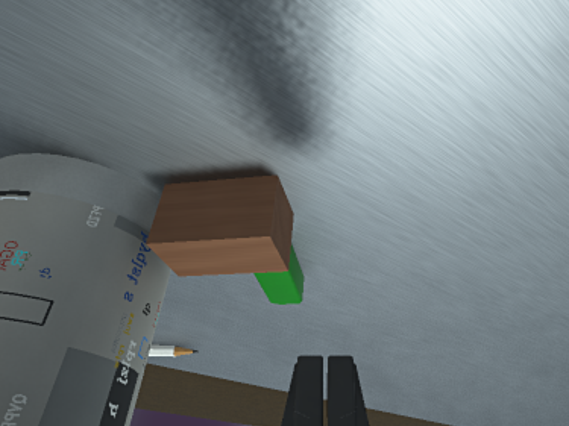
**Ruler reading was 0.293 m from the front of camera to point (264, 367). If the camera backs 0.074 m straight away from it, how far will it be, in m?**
0.367 m

